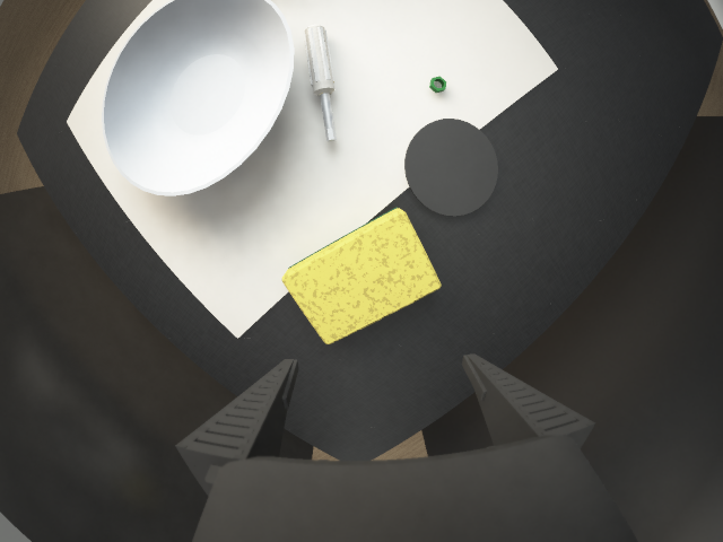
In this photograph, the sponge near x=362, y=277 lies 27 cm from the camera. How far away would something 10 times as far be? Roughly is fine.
270 cm
